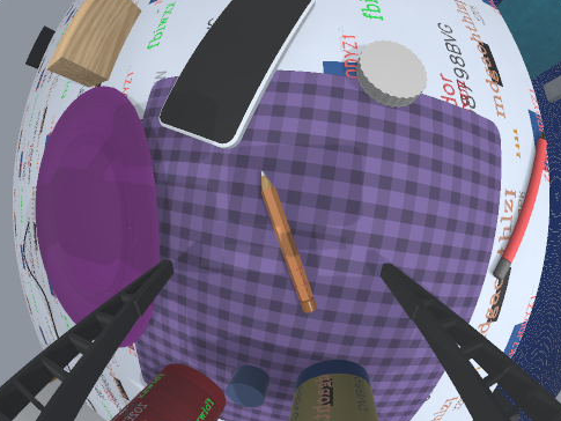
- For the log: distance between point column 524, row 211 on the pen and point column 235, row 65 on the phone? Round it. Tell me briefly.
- That's roughly 0.24 m.
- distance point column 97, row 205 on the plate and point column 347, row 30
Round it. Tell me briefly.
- Looks like 0.25 m.
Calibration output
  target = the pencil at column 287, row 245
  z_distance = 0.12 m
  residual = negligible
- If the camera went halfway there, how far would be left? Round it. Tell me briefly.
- That comes to 0.06 m.
